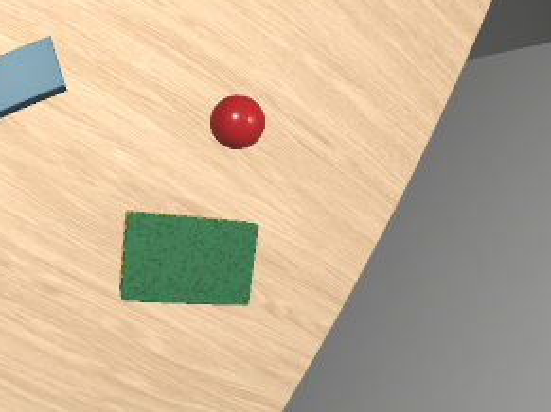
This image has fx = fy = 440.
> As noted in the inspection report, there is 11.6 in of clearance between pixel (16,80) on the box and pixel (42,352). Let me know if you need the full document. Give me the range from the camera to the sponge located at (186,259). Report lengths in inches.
17.7
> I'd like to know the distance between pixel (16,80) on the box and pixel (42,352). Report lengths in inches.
11.6
